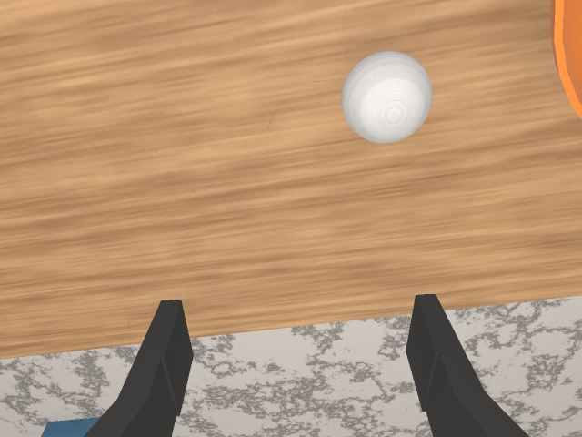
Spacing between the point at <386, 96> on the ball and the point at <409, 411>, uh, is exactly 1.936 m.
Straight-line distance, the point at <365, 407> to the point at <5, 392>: 1.505 m.
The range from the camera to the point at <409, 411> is 1.855 m.
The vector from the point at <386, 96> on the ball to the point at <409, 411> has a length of 1.936 m.
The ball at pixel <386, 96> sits 0.19 m from the camera.
